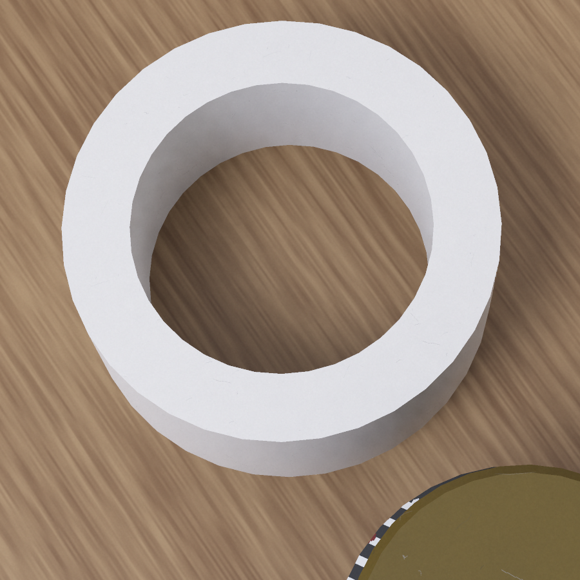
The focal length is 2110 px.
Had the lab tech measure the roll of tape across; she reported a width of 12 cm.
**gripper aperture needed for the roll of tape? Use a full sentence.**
Measured across, the roll of tape comes to 12 cm.

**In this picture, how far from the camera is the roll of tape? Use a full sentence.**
The camera sees the roll of tape at a depth of 61 cm.

